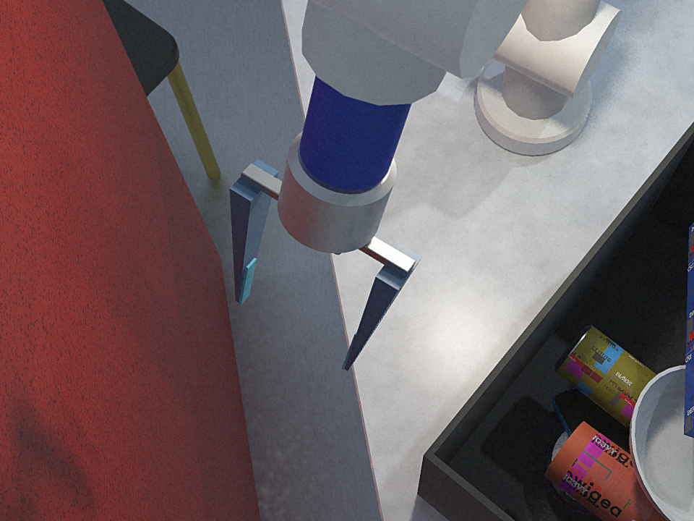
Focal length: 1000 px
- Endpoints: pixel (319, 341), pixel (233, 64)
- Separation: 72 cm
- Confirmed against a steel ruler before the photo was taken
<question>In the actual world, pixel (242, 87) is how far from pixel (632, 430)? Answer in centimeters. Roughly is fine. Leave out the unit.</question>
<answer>167</answer>
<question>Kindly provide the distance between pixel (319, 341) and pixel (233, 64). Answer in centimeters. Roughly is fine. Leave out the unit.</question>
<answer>72</answer>
